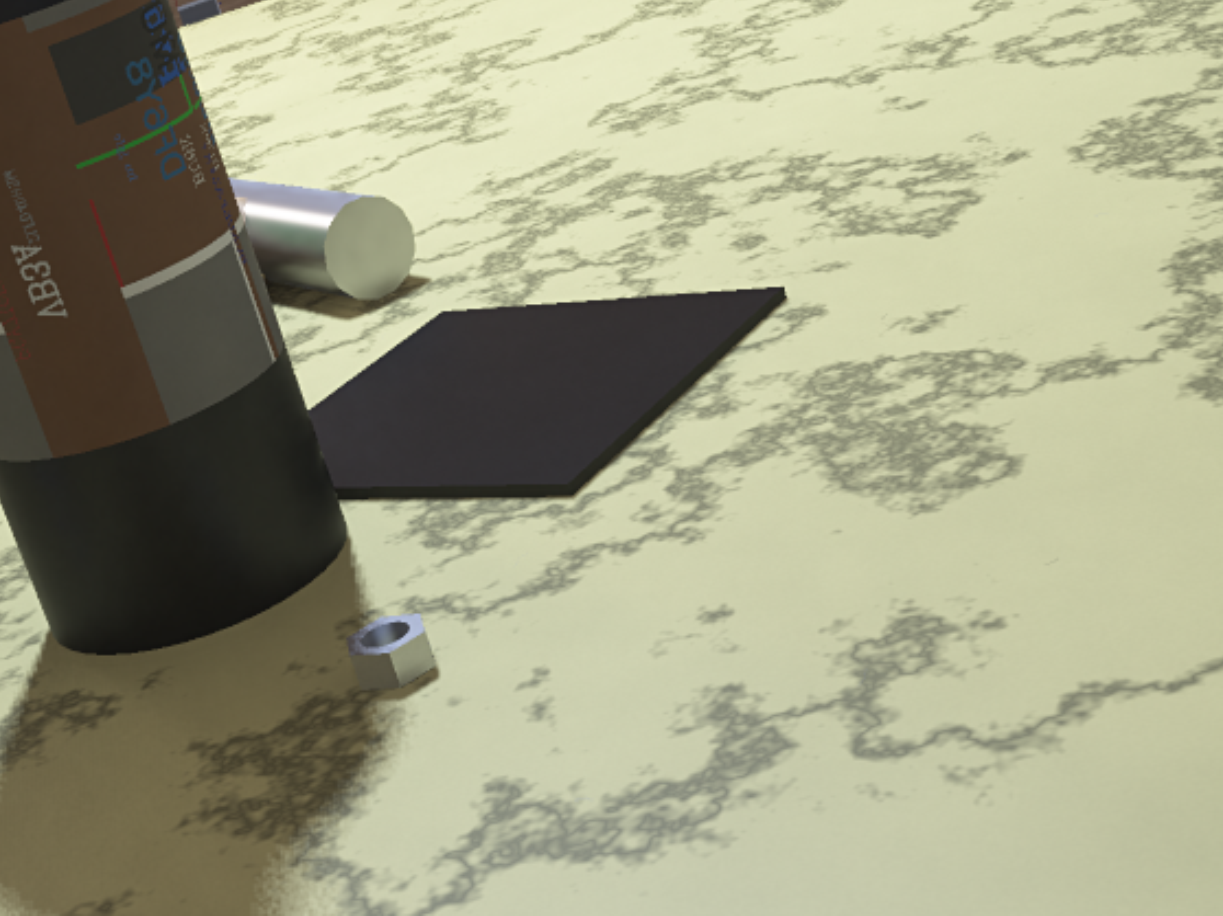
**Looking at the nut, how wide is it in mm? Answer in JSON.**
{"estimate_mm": 13}

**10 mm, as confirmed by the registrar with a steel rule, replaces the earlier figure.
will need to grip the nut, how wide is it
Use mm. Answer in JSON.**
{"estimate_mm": 10}

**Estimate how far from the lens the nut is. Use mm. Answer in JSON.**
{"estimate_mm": 286}

